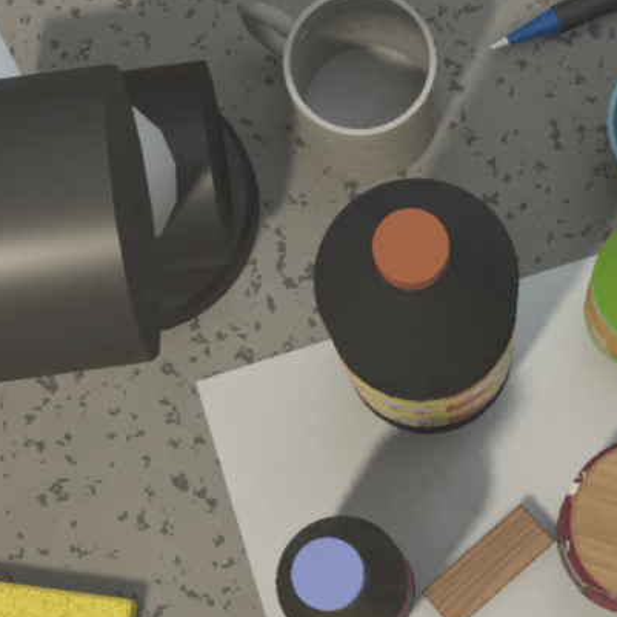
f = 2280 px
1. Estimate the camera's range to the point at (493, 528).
1166 mm.
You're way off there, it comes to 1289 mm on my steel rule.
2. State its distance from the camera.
1289 mm.
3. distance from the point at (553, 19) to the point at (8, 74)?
538 mm.
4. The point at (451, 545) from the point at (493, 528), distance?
31 mm.
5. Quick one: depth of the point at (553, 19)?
1335 mm.
